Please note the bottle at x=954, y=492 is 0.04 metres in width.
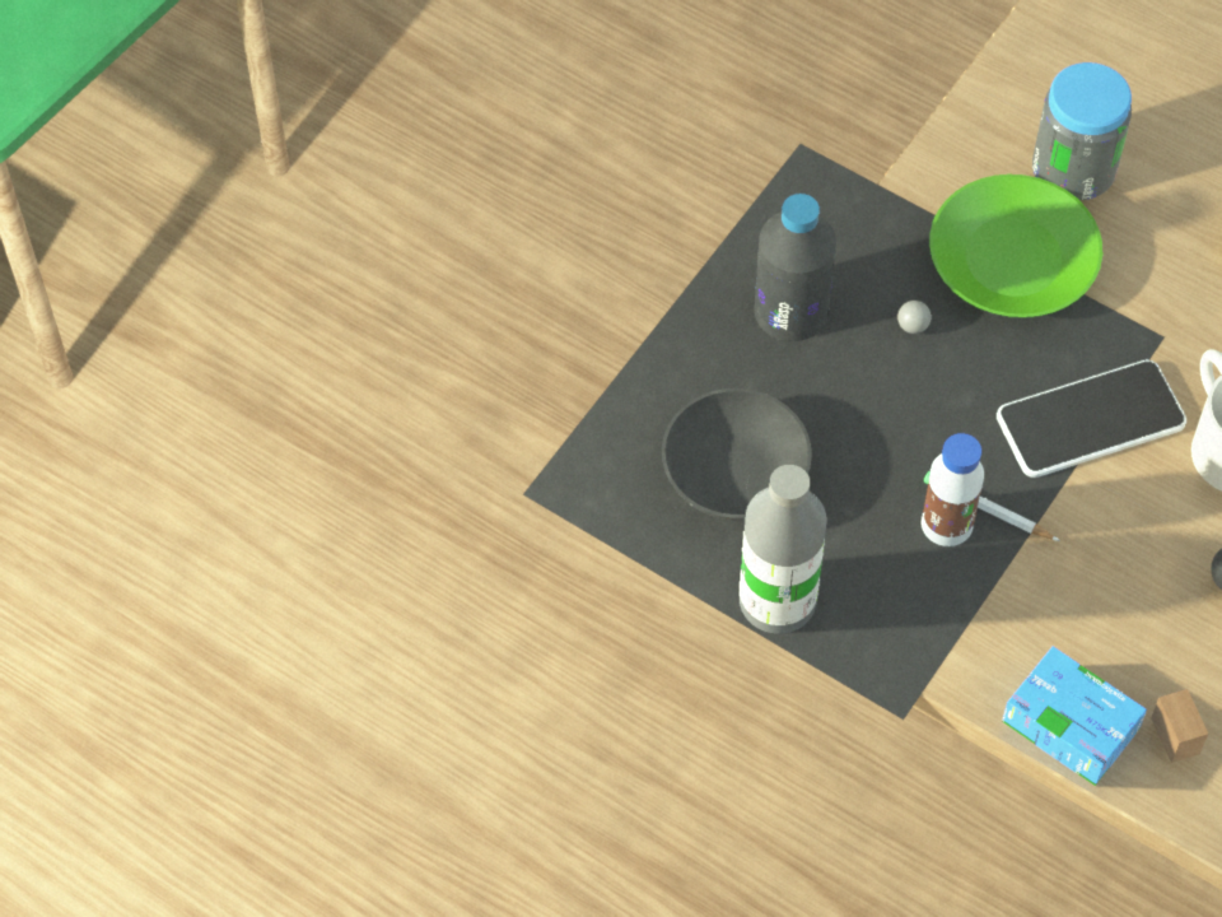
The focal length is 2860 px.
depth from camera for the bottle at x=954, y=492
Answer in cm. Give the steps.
Actual size ≈ 4.0 cm (from the question)
Opposite edges: (928, 484), (979, 494)
Size in pixels = √((979 − 928)² + (494 − 484)²) = 52 px
Distance from the camera = focal length × actual size ÷ size in pixels = 2860 × 4.0 ÷ 52 = 220.0 cm
